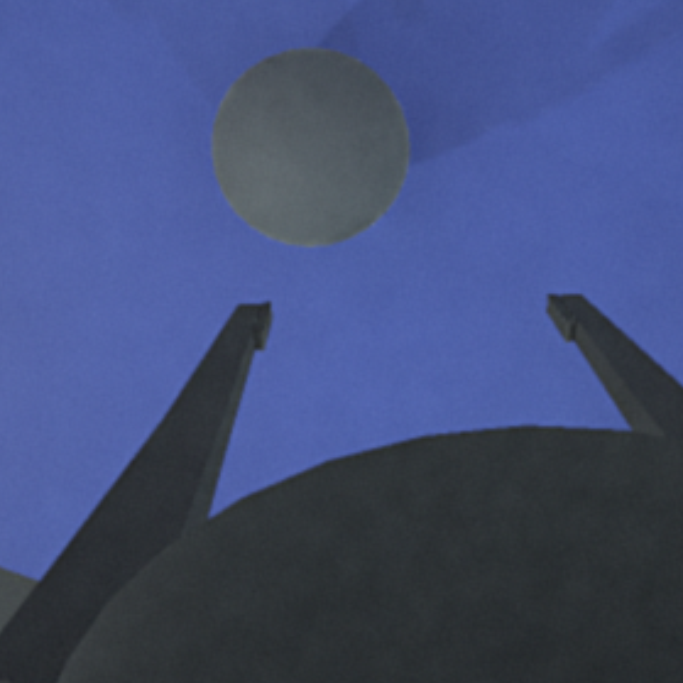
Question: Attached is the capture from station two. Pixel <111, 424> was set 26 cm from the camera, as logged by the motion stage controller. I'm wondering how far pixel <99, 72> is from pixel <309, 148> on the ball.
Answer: 9 cm

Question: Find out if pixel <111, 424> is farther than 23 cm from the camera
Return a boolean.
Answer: true

